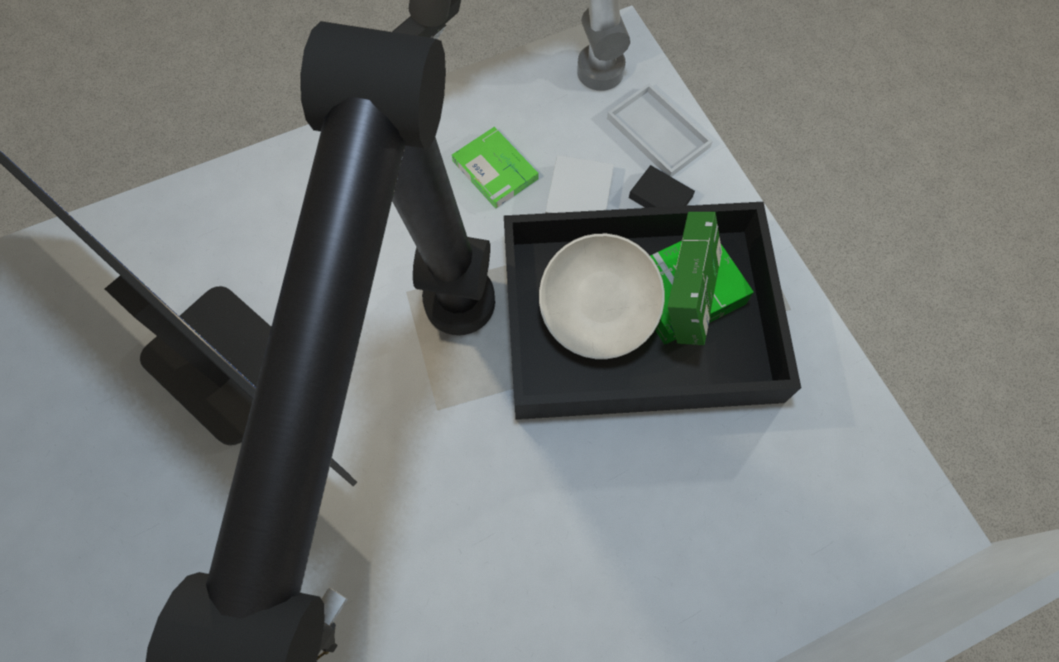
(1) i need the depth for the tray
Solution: That's 1316mm.
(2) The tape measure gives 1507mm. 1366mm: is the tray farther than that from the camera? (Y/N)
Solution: Y
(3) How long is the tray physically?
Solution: 185mm end to end.
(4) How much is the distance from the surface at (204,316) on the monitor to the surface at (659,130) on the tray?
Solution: Straight line: 916mm.
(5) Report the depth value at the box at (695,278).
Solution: 1187mm from the camera.
